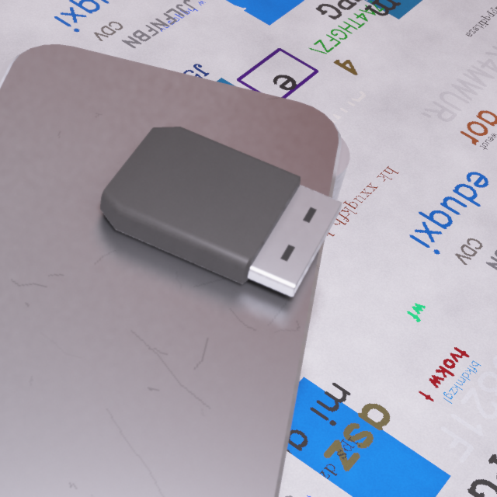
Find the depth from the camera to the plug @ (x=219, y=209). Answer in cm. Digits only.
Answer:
29.9
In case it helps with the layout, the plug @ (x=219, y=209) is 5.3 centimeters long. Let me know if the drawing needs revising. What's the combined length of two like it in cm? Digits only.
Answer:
10.6
